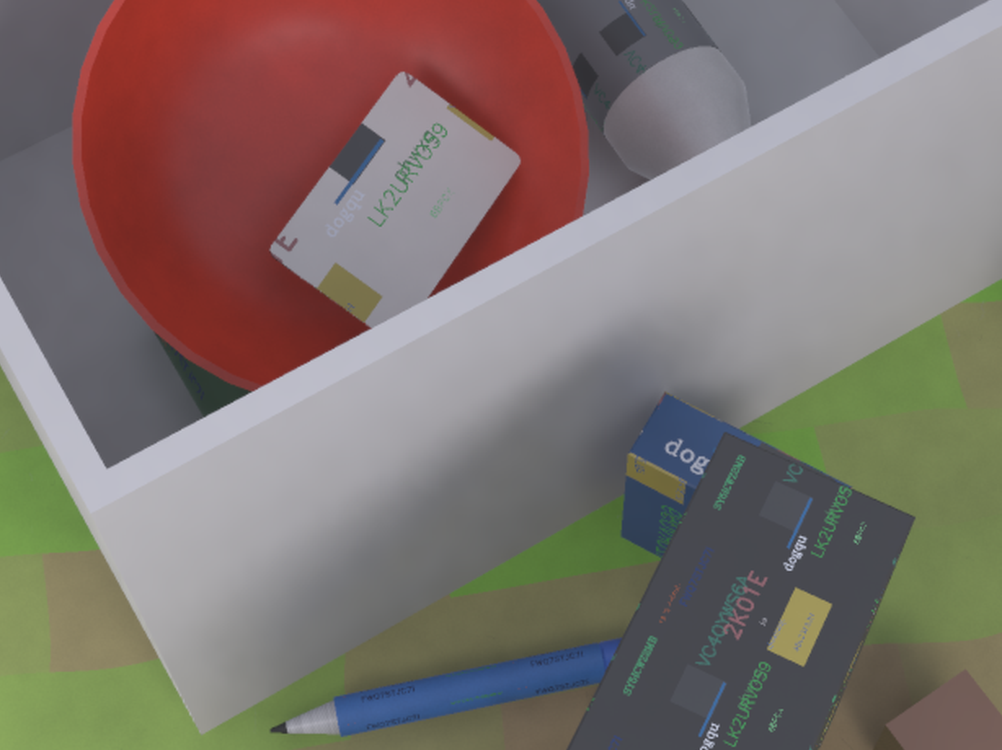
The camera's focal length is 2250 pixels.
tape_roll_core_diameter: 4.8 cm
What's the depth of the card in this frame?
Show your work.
Real size ~ 5.3 cm
Edges: (335, 161), (457, 251)
Apparent size = sqrt((457 - 335)**2 + (251 - 161)**2) = 152 px
Depth = focal length * real size / apparent size = 2250 * 5.3 / 152 = 78.5 cm
